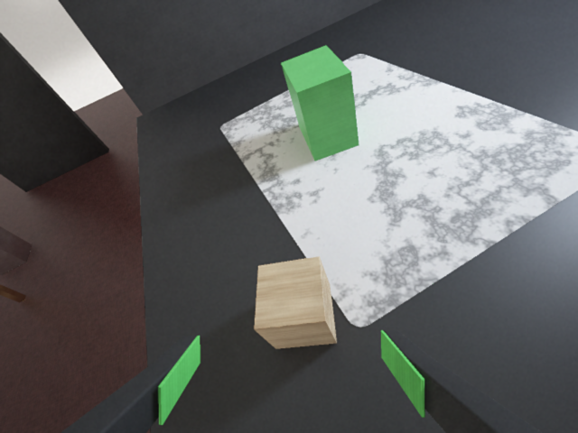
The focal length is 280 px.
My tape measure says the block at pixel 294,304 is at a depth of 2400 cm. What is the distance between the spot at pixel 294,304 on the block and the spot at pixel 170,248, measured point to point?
About 20.5 cm.
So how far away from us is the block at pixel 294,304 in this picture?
2400 cm can't be right. It looks like about 19.5 cm.
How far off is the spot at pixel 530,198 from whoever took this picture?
About 25 cm.
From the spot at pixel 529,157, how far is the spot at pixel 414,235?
About 14.6 cm.
